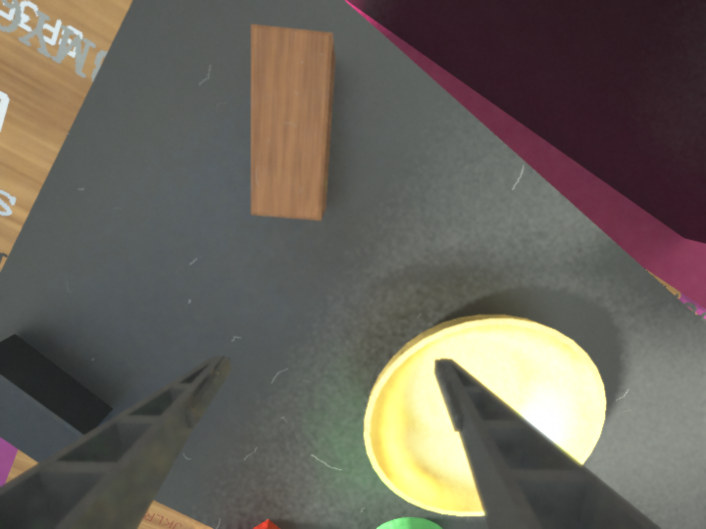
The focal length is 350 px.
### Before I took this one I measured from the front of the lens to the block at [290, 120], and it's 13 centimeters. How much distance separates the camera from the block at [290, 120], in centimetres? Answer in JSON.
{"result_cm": 13}

